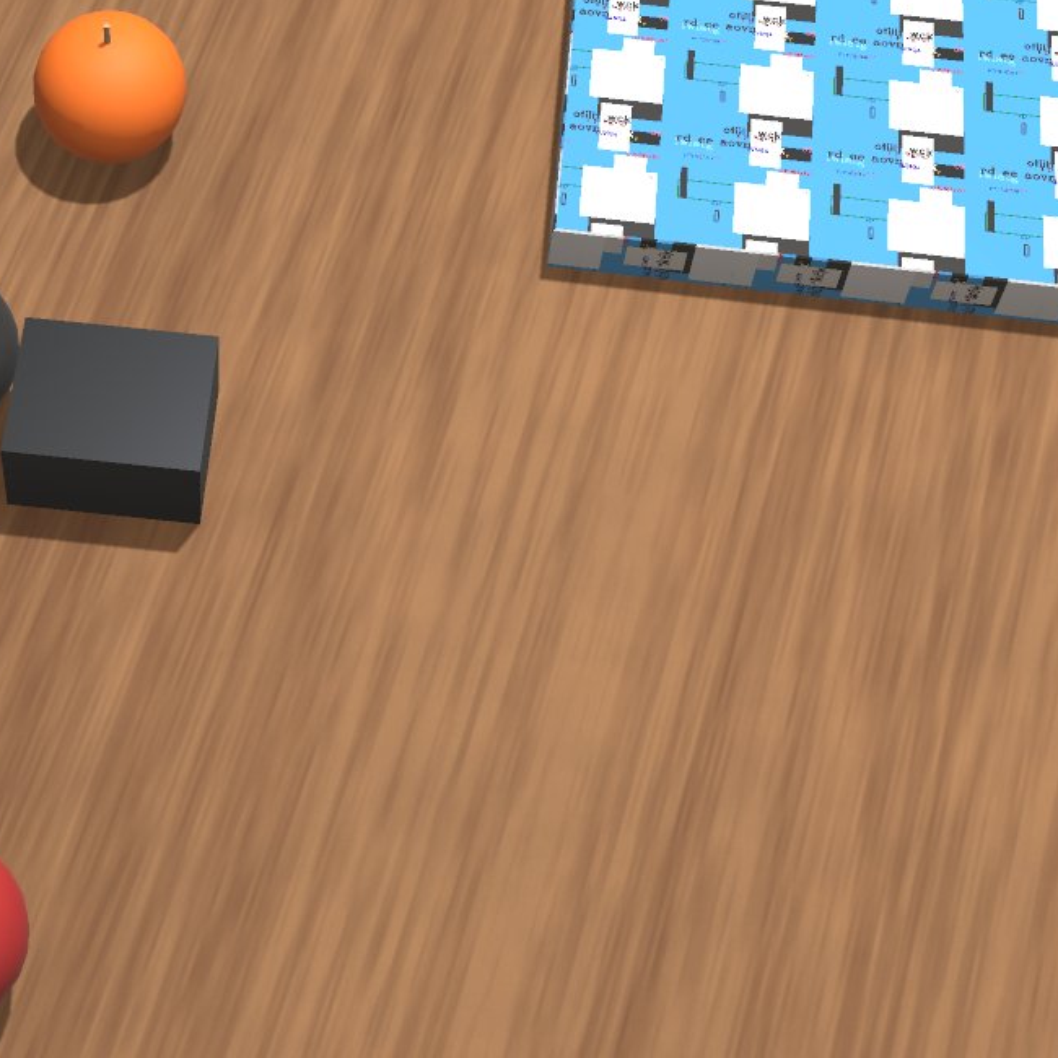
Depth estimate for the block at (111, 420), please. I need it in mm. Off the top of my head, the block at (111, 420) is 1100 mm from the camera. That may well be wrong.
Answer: 1023
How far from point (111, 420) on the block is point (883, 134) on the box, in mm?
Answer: 342
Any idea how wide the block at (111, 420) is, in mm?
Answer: 77
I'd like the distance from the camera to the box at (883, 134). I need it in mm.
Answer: 1111
